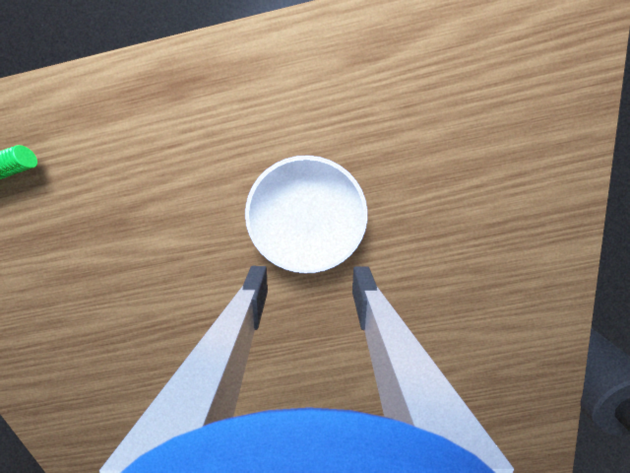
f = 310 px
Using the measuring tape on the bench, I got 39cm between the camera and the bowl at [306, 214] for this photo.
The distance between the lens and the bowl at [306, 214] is 39cm.
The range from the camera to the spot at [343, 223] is 38.8cm.
